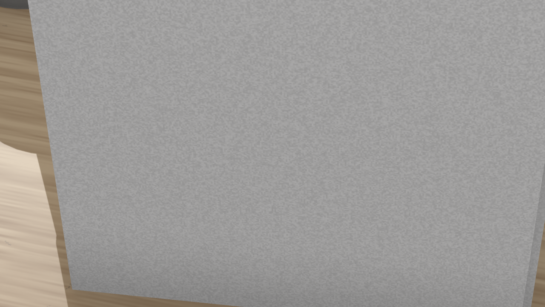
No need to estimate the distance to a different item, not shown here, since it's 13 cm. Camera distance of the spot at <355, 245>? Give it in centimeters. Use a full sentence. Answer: The spot at <355, 245> has a depth from the camera of 56 cm.
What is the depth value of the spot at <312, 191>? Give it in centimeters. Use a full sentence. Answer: The range from the camera to the spot at <312, 191> is 54 cm.
